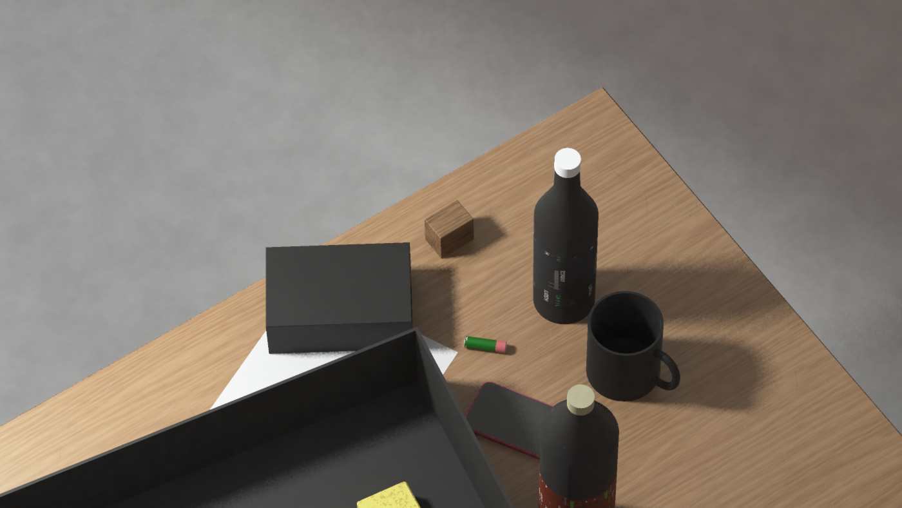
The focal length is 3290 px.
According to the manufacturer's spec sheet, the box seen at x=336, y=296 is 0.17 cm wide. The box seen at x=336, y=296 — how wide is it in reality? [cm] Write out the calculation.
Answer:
0.17 cm can't be right, so I'll go by the picture.
Depth ≈ 395.7 cm
Edges: (265, 300), (411, 295)
Apparent size = sqrt((411 - 265)^2 + (300 - 295)^2) = 146 px
Physical size = depth * apparent size / focal length = 395.7 * 146 / 3290 = 17.6 cm
